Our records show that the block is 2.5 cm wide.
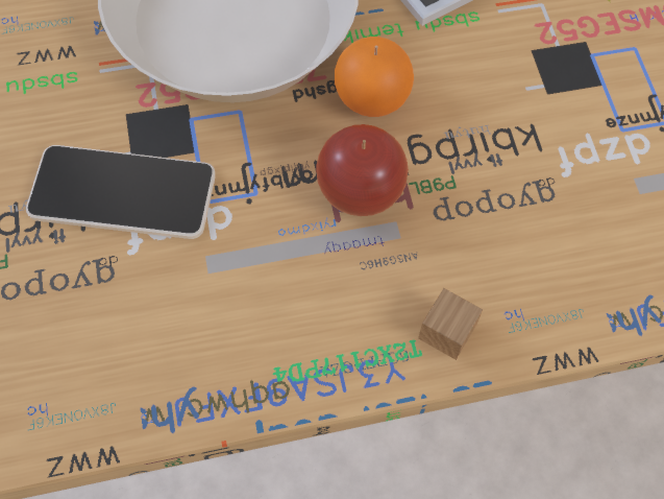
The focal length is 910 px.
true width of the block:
2.5 cm
